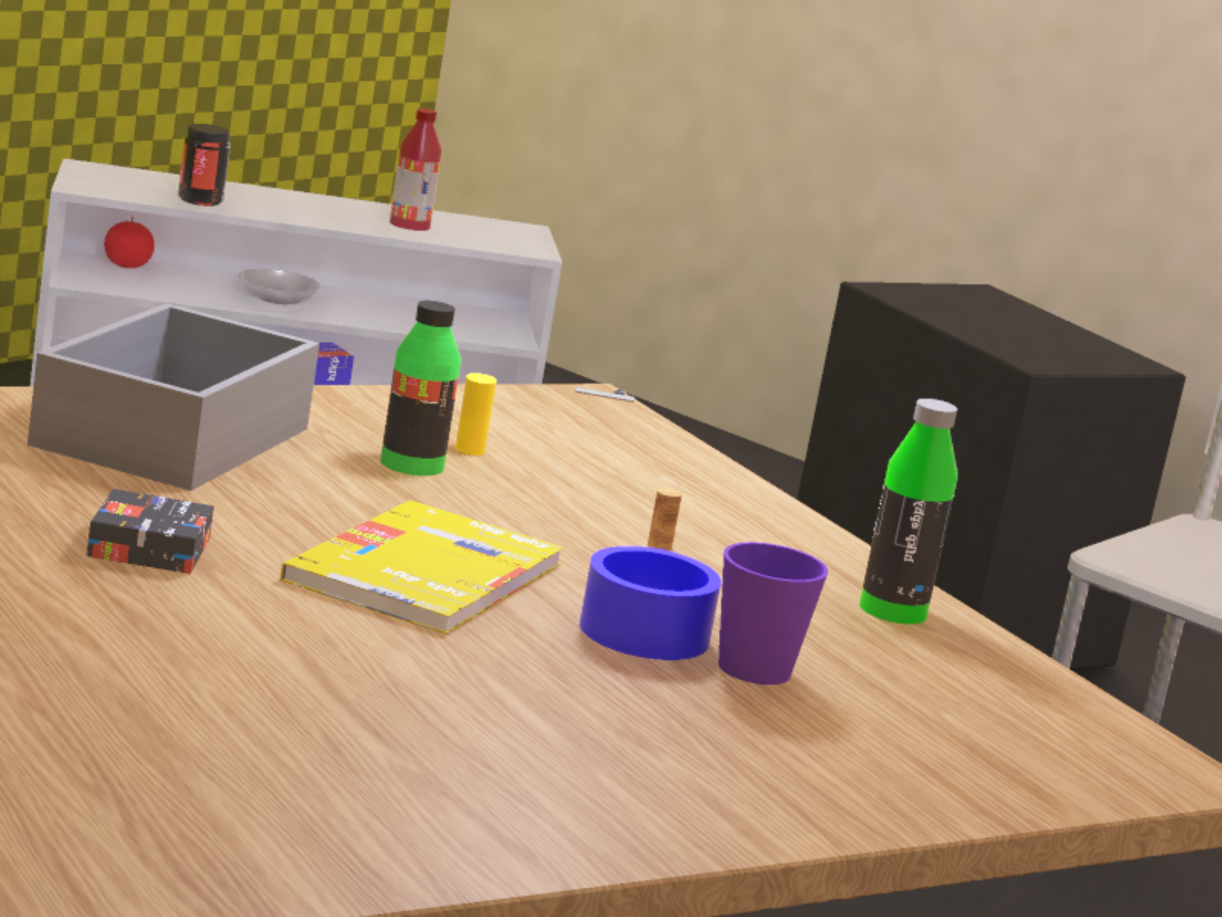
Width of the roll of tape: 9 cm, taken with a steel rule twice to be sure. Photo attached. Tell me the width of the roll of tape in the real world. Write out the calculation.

True size = 9.0 cm (your figure)
So the width is 9.0 cm.
